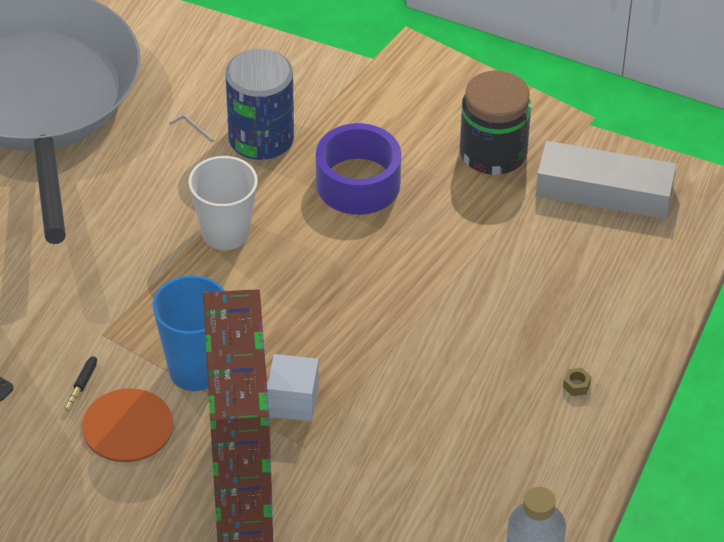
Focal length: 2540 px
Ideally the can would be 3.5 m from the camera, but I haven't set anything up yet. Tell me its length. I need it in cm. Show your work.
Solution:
Distance from the camera ≈ 281.8 cm
Edge pixels: (258, 49), (261, 159)
Span in the image = sqrt((261 - 258)^2 + (159 - 49)^2) = 110 px
True span = distance from the camera * span in the image / focal length = 281.8 * 110 / 2540 = 12.2 cm
